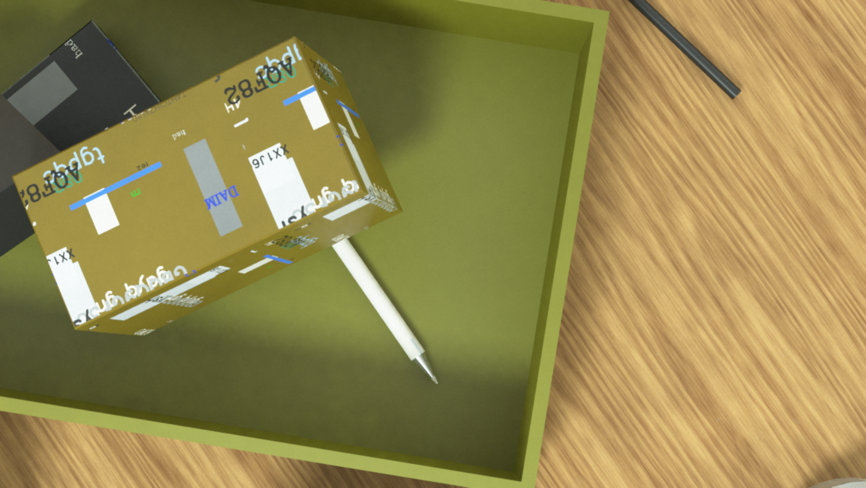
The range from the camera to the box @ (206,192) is 68.1 centimetres.
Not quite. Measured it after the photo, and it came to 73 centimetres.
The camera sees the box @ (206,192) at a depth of 73 centimetres.
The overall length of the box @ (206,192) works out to 15 centimetres.
